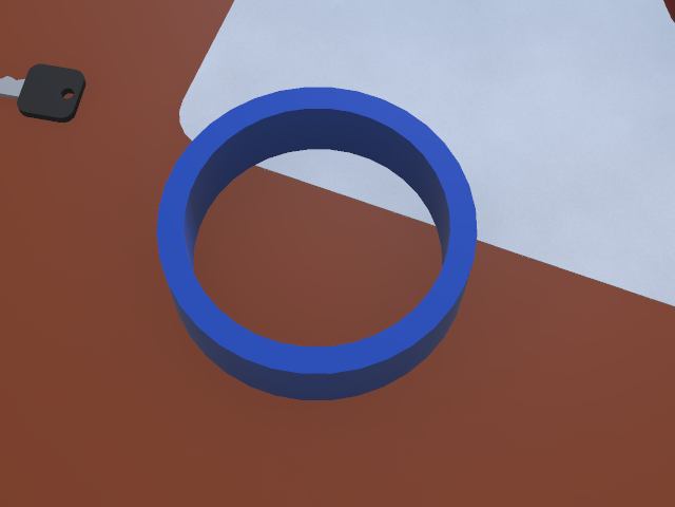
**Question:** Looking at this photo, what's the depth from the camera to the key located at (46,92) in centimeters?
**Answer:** 35 cm

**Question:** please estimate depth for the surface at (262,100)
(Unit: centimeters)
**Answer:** 32.4 cm

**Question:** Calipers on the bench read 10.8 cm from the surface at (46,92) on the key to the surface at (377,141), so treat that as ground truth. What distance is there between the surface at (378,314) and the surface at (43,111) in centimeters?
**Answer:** 12.5 cm

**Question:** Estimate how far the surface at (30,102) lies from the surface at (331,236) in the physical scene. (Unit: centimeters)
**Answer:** 10.6 cm

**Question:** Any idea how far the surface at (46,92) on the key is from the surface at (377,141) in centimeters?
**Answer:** 10.8 cm

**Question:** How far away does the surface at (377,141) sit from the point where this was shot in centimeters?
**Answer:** 32.6 cm

